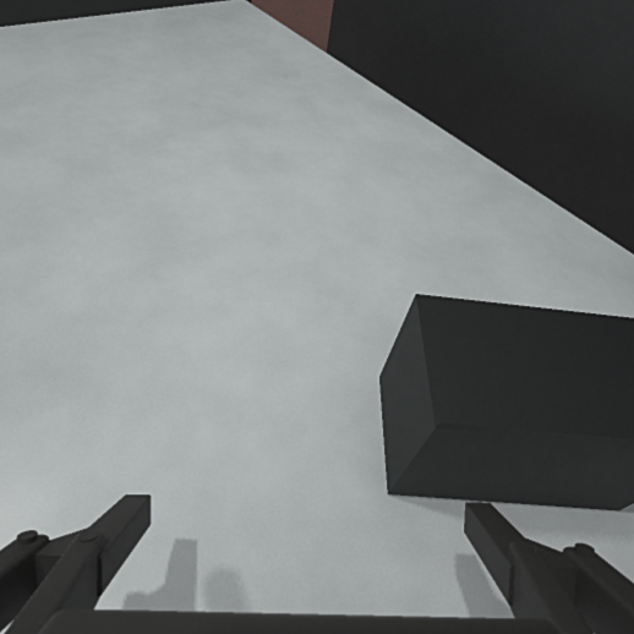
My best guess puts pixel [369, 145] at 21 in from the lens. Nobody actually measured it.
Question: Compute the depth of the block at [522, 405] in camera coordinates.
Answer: 6.6 in

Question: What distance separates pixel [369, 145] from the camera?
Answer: 15.6 in

